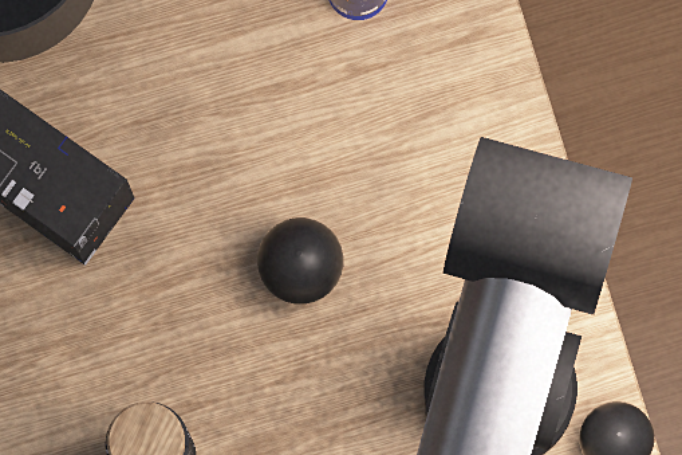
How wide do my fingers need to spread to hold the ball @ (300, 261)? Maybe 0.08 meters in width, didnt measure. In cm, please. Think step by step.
Depth ≈ 263.1 cm
Opposite edges: (257, 261), (342, 261)
Size in the image = 342 − 257 = 85 px
Focal length ≈ 3440 px
True size = depth × size in the image / focal length = 263.1 × 85 / 3440 = 6.5 cm
